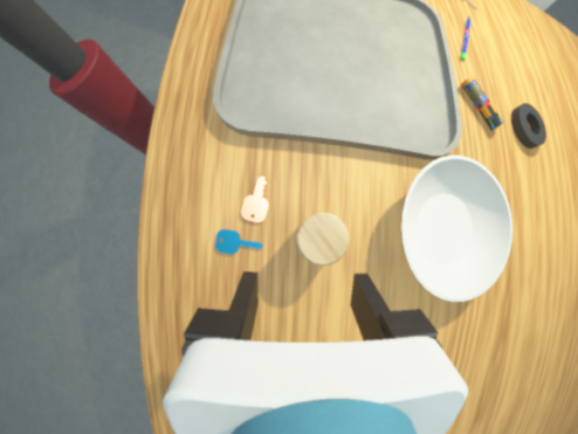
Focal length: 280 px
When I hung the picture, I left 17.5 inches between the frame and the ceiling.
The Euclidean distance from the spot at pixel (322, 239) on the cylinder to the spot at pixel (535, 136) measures 13.2 inches.
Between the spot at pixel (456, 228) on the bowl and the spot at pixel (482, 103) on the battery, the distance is 6.3 inches.
